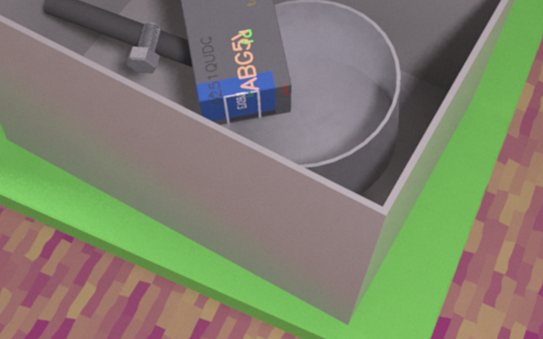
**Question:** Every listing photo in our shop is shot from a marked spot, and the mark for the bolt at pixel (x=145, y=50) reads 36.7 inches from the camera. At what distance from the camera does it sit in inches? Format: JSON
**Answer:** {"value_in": 36.7}

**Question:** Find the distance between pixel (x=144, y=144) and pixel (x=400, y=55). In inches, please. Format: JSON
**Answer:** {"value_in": 16.4}

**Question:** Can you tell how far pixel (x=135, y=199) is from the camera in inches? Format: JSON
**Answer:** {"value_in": 41.2}

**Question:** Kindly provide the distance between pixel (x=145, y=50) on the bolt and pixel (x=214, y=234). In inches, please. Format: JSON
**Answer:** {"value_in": 8.9}

